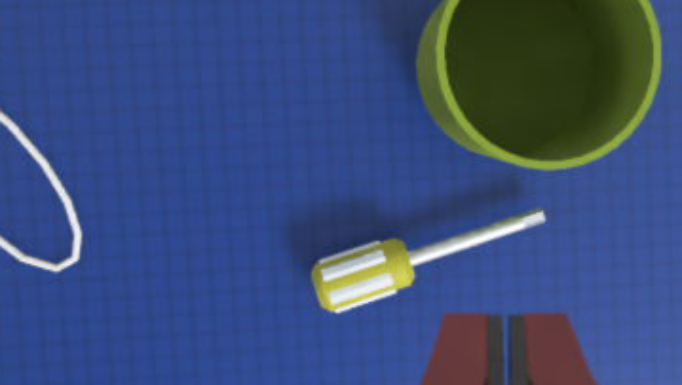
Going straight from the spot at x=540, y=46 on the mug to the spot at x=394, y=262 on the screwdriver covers 118 millimetres.
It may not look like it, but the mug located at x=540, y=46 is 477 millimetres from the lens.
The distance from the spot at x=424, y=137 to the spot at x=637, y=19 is 123 millimetres.
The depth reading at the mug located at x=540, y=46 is 477 millimetres.
